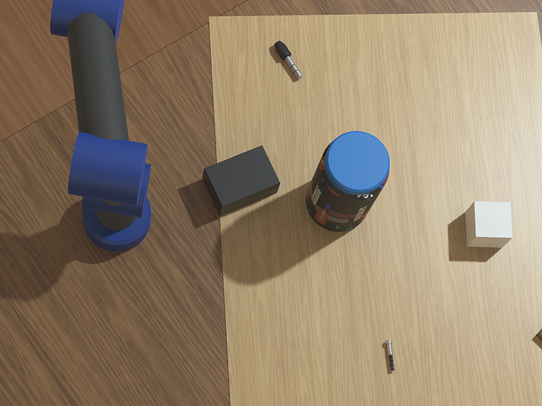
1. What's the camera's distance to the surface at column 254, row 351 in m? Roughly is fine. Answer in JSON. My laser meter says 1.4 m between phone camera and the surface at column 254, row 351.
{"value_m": 1.4}
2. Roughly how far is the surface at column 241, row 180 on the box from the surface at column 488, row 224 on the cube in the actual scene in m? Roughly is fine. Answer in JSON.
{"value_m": 0.3}
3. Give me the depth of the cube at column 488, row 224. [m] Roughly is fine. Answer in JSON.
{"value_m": 1.4}
